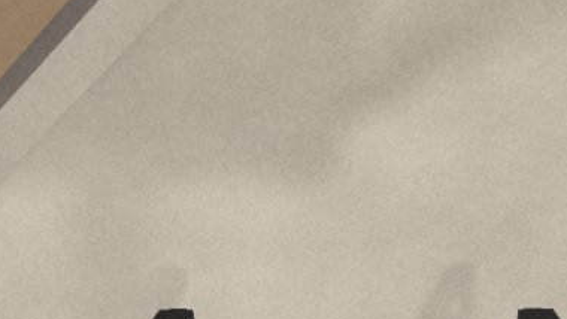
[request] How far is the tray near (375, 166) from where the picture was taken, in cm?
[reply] 16.1
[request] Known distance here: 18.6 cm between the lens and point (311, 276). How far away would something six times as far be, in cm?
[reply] 111.6
